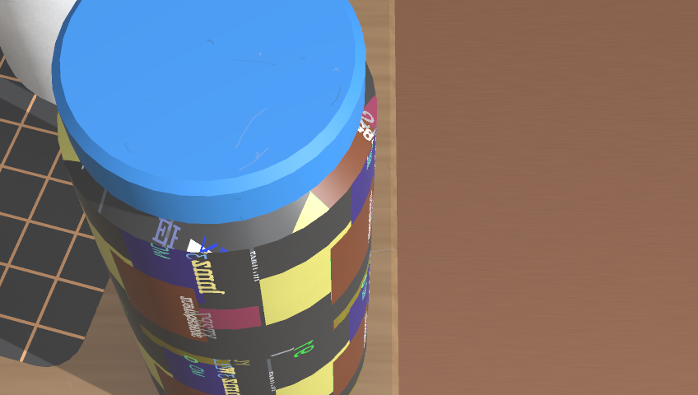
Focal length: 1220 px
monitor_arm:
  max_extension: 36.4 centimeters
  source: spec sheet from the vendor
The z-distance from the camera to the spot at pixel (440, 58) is 132.7 centimeters.
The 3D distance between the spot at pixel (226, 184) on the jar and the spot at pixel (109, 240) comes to 4.1 centimeters.
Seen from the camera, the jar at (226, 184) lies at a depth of 21.8 centimeters.
